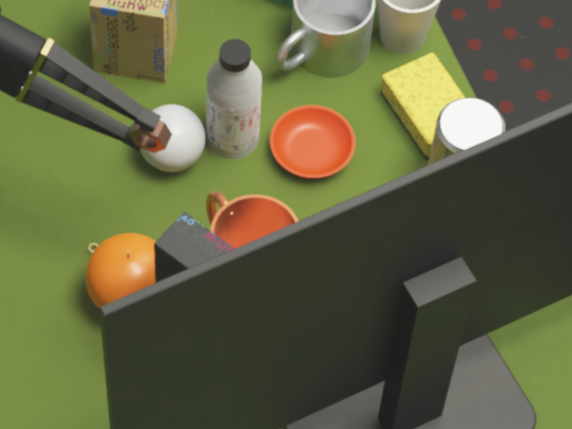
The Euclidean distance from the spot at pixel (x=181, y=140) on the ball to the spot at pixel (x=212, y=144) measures 0.06 m.
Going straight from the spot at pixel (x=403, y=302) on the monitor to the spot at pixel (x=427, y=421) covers 0.24 m.
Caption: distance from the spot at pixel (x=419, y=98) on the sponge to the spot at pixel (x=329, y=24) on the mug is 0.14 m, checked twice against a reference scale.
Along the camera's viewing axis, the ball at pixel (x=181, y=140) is 1.95 m out.
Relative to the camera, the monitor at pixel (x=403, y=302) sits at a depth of 1.66 m.
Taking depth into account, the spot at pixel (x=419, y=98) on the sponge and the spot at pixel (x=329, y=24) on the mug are 0.14 m apart.
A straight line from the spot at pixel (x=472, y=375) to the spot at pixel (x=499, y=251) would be 0.24 m long.
